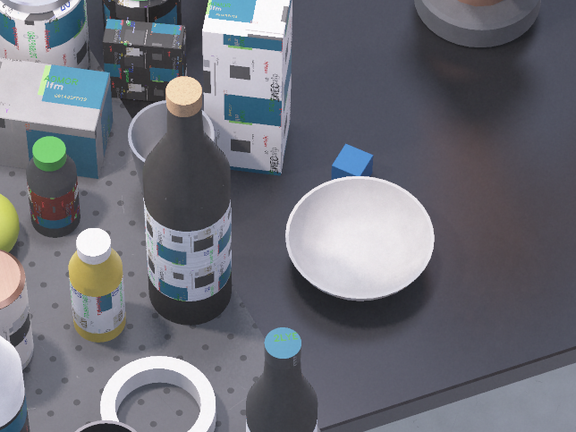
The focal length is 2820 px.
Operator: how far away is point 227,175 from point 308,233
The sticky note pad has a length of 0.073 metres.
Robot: 0.2 metres
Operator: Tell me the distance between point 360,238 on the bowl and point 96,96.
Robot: 0.28 metres
